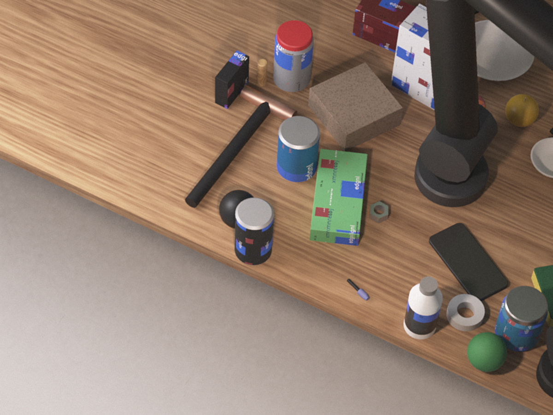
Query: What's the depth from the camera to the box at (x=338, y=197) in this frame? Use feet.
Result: 9.1 feet
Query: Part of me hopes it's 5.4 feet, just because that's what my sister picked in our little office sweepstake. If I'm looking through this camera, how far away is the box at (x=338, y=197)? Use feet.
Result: 9.1 feet
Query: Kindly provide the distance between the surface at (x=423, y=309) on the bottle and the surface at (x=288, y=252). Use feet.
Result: 1 foot
